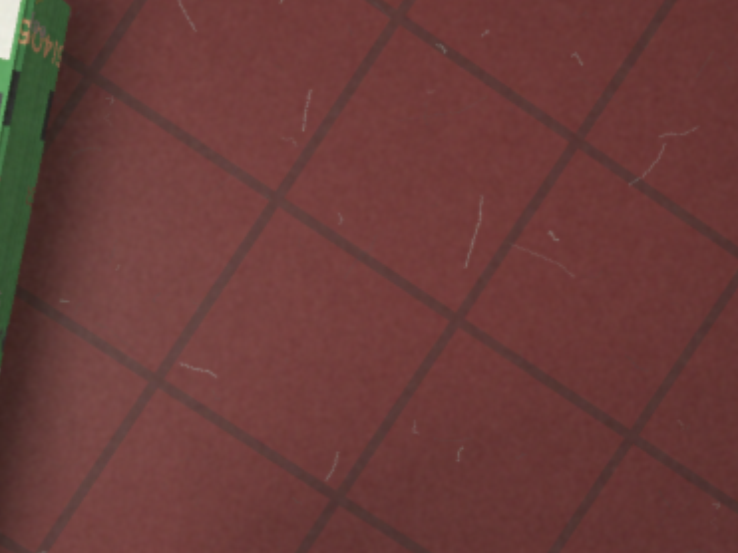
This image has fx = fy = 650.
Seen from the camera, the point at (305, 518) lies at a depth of 13.9 centimetres.
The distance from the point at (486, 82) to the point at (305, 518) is 10.2 centimetres.
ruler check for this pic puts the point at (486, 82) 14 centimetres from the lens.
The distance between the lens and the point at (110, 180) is 13.9 centimetres.
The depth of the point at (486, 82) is 14 centimetres.
